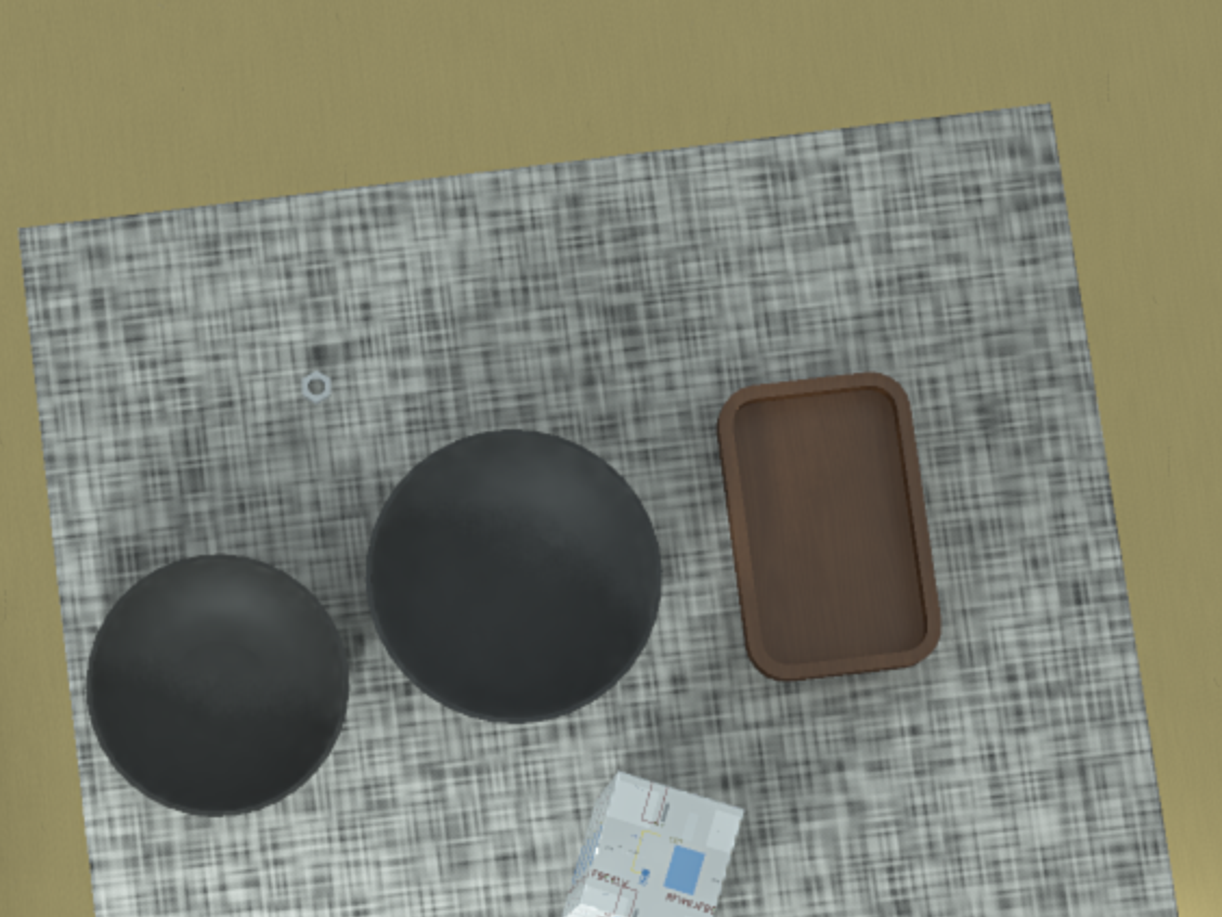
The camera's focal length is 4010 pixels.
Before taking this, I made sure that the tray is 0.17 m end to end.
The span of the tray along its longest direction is 0.17 m.
